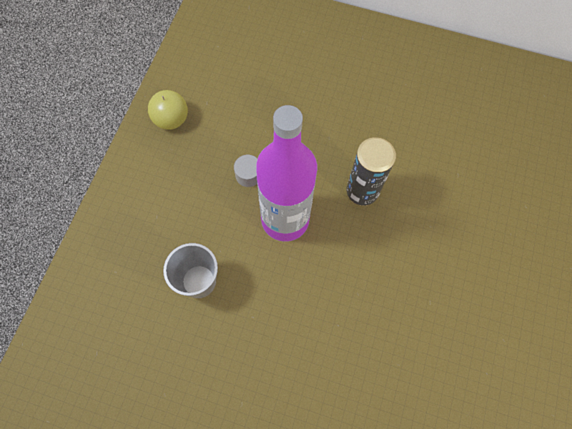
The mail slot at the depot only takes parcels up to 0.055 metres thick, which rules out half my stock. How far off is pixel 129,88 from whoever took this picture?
That's 1.863 metres.

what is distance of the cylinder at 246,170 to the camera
Close to 0.795 metres.

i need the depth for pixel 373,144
I'd estimate 0.698 metres.

